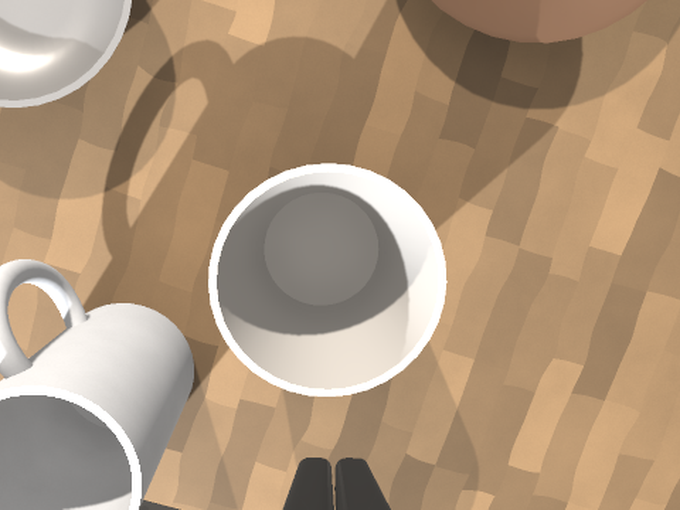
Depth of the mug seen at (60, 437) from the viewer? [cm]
Approx. 30 cm.
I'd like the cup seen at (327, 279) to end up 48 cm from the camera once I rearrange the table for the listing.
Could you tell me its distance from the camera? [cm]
Approx. 32.2 cm.
